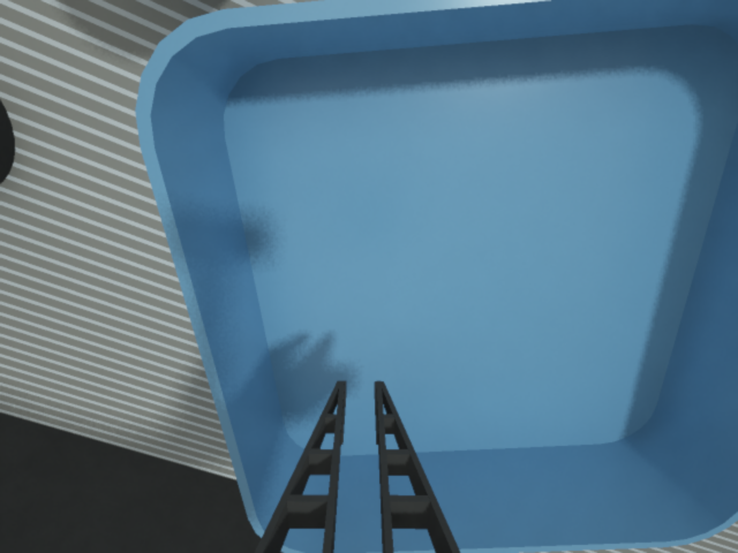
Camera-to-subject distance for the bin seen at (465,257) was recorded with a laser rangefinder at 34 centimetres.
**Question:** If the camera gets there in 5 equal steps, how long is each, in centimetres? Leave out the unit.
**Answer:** 6.8

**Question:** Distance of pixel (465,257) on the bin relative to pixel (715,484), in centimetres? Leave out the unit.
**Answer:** 29.6

